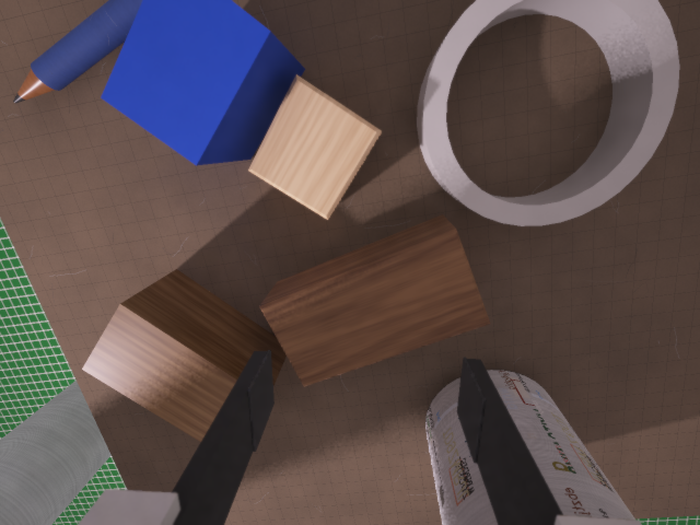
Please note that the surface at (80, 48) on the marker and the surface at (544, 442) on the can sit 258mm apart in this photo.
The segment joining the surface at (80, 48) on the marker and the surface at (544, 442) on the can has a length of 258mm.
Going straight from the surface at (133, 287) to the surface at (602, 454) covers 293mm.
